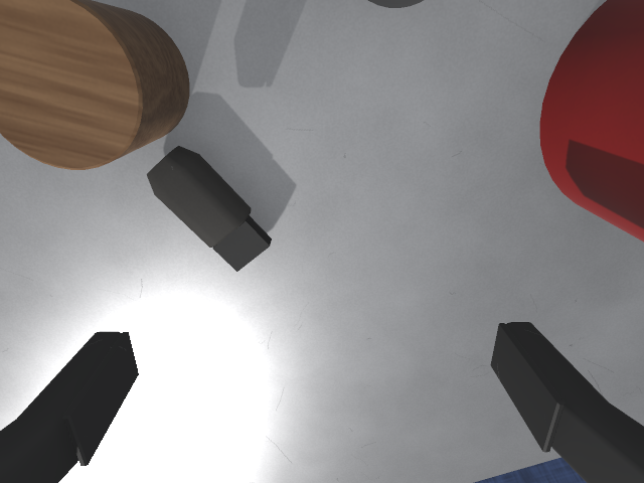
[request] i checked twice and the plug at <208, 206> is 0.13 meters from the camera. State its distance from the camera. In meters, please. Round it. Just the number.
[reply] 0.13
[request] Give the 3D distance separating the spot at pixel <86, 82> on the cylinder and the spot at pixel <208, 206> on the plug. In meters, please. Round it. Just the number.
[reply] 0.05
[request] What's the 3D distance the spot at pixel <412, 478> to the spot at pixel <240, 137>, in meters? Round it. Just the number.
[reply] 0.19
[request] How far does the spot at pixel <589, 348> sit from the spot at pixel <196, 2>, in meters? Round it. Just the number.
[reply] 0.2
